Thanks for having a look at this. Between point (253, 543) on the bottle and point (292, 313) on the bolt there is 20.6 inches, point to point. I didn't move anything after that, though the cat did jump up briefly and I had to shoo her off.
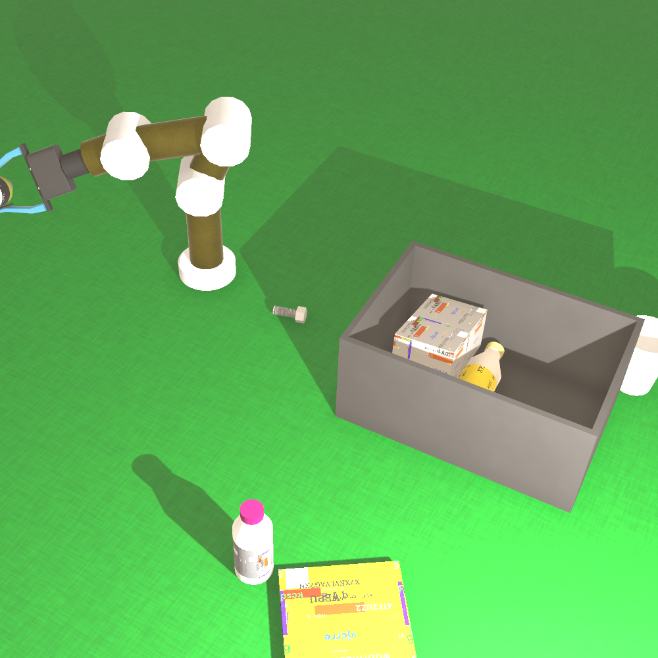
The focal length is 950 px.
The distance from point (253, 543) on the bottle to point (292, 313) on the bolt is 20.6 inches.
